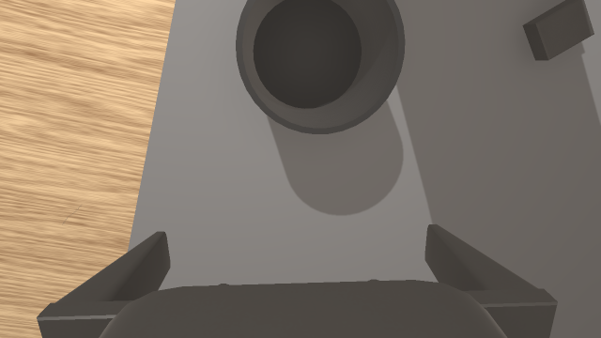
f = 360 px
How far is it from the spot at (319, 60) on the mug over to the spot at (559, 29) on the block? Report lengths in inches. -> 6 in
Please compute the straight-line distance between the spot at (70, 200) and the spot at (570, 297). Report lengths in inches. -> 16 in
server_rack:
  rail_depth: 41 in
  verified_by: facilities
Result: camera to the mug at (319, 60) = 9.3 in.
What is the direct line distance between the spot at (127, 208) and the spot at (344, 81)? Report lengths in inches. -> 7 in
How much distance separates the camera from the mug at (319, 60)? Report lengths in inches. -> 9.3 in
